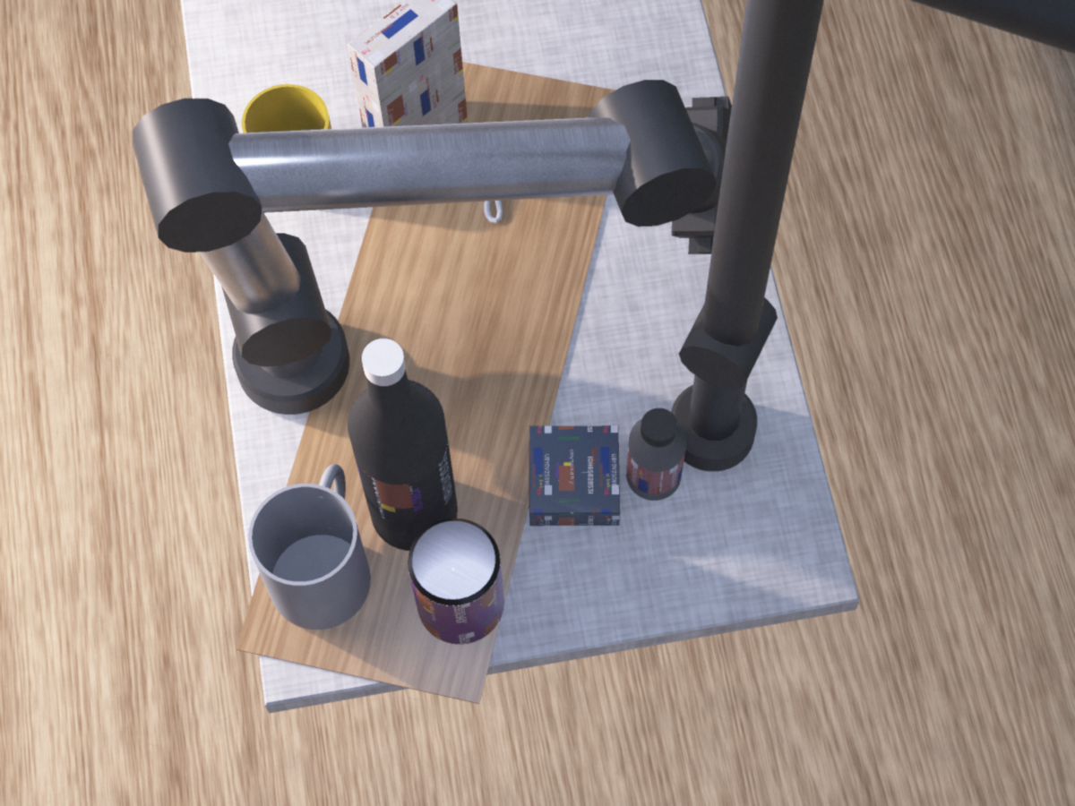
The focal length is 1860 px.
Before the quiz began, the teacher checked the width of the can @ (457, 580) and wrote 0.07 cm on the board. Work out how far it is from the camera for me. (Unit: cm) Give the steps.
0.07 cm can't be right, so I'll go by the picture.
True span ≈ 7.1 cm
Edges: (412, 586), (501, 575)
Apparent span = √((501 - 412)² + (586 - 575)²) = 90 px
Distance from the camera = focal length · true span / apparent span = 1860 · 7.1 / 90 = 146.7 cm
